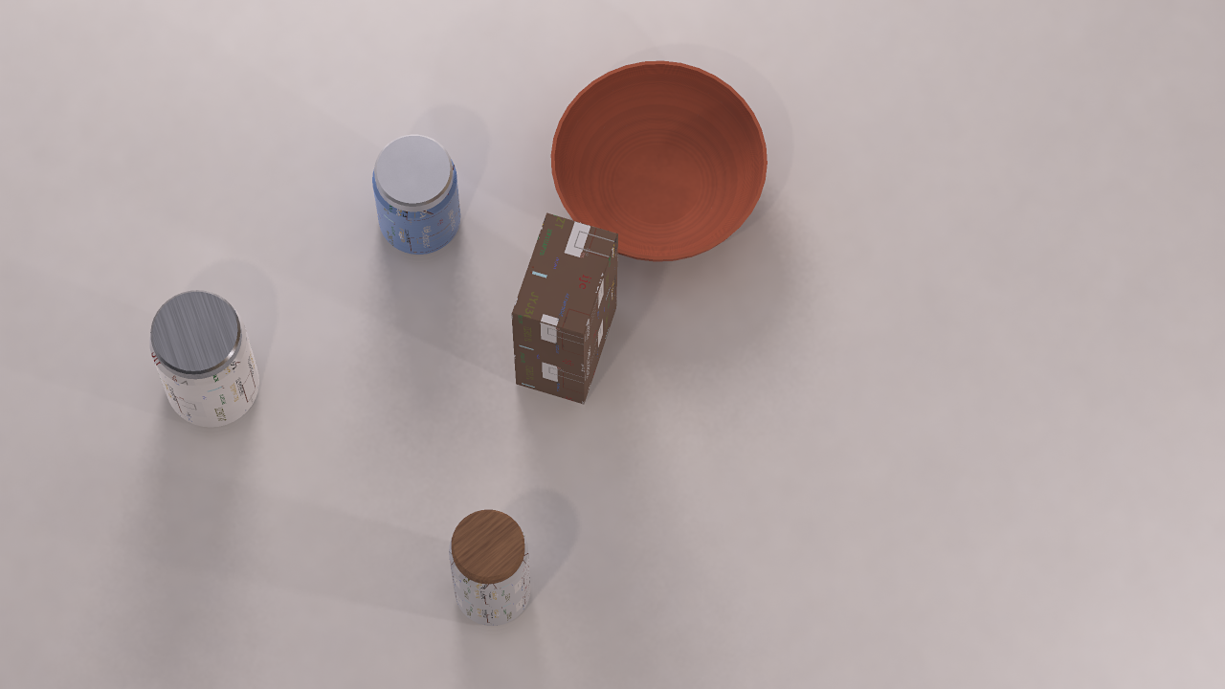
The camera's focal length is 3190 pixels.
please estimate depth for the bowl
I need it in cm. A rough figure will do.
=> ~265 centimeters
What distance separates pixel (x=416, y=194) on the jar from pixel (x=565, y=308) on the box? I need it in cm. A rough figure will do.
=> ~18 centimeters
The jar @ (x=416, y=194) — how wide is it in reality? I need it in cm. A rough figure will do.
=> ~7 centimeters
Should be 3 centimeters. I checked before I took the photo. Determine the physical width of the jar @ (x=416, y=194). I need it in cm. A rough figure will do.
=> 3 centimeters
